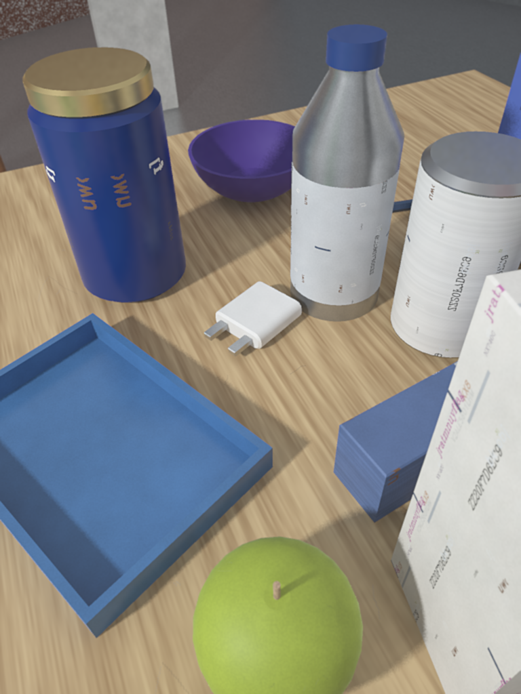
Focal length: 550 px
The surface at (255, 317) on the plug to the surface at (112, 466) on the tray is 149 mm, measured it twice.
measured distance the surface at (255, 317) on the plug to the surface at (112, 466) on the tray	149 mm
